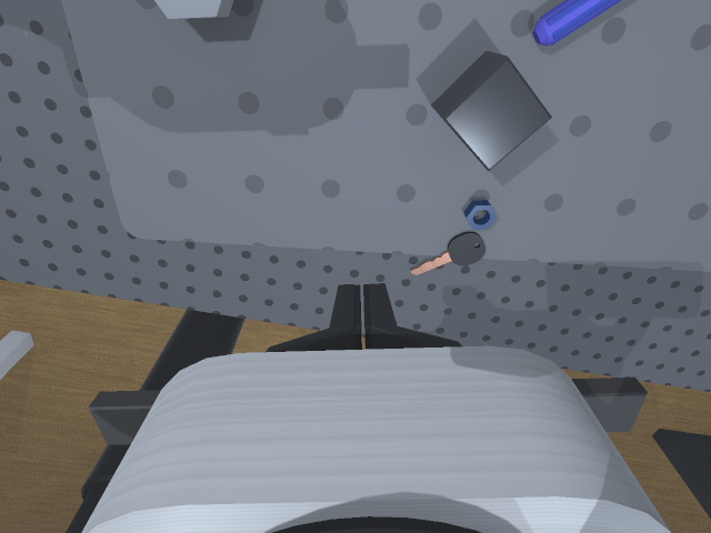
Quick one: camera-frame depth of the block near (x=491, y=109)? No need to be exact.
~7 inches.
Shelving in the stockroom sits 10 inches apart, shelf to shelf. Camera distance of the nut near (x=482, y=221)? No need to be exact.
~10 inches.
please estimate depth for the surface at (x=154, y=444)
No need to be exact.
~3 inches.
